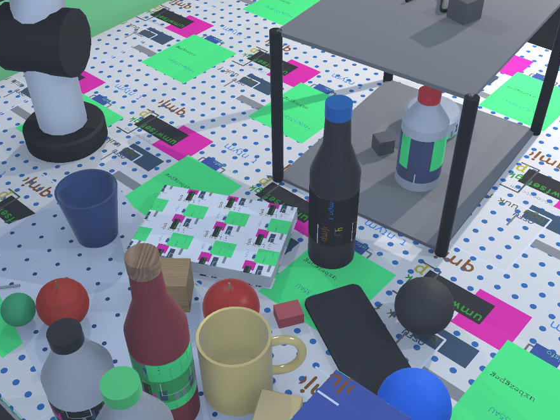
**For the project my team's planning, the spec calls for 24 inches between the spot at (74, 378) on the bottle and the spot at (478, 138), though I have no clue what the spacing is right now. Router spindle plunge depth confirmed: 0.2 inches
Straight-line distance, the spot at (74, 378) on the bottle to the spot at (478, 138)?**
It comes to 28.6 inches.

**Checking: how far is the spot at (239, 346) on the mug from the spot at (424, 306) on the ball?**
It comes to 8.2 inches.

